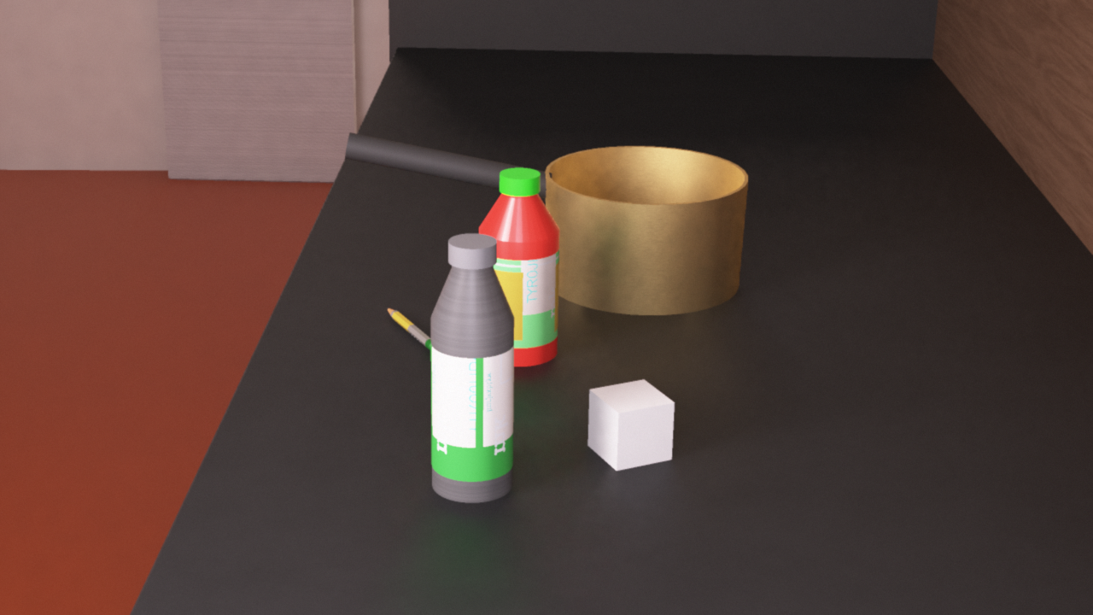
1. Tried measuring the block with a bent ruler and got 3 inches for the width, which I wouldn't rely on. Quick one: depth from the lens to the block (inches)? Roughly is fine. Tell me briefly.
Around 45 inches.
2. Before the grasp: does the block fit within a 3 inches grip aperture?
yes
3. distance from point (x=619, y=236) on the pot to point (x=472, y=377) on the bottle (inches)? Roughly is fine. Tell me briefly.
~14 inches
